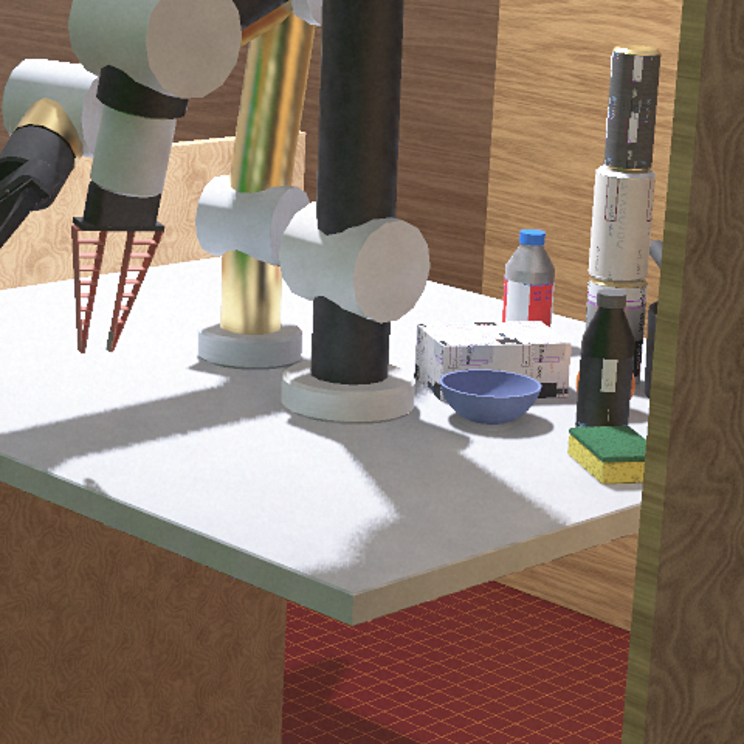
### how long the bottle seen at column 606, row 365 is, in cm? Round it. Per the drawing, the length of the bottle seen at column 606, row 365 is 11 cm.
The answer is 11 cm.

